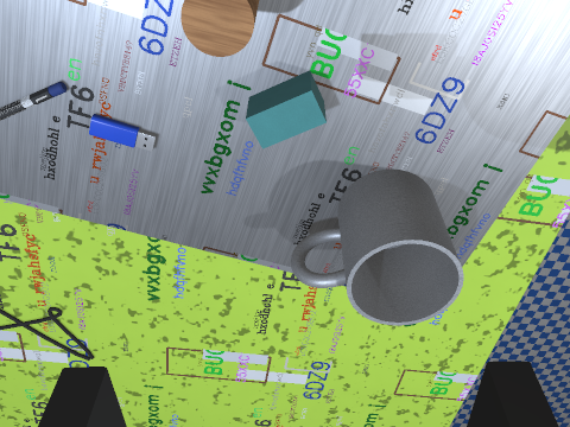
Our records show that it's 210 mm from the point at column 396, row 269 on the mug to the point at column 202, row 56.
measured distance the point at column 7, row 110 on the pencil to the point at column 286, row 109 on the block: 188 mm
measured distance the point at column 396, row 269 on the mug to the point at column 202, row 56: 210 mm
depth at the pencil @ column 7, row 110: 358 mm
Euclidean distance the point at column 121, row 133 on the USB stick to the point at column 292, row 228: 146 mm
